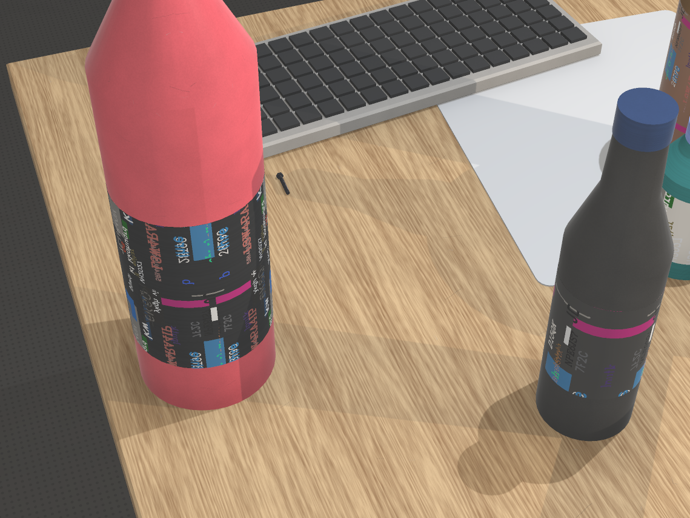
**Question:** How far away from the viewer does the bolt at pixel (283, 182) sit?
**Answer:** 901 mm

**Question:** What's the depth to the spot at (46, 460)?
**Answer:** 1586 mm

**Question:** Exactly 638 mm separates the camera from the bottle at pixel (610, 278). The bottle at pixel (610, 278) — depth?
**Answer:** 638 mm

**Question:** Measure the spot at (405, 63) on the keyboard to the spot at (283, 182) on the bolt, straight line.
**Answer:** 164 mm

